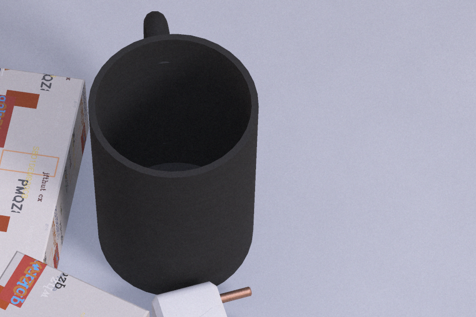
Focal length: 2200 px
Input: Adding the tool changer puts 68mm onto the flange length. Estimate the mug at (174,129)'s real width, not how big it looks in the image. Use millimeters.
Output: approx. 71mm
